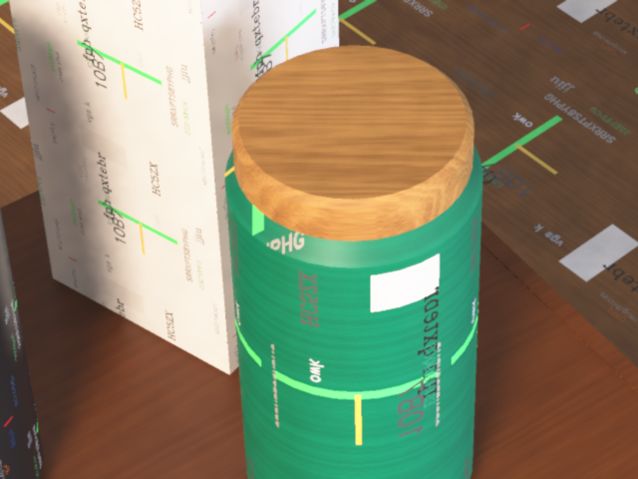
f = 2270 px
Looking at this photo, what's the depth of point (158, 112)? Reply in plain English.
Measured from the camera, point (158, 112) is 66 centimetres away.

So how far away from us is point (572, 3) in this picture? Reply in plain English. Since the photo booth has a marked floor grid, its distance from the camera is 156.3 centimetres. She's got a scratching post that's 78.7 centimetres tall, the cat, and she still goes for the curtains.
Measured from the camera, point (572, 3) is 156.3 centimetres away.

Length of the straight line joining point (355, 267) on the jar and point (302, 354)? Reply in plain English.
A straight line from point (355, 267) on the jar to point (302, 354) would be 3.9 centimetres long.

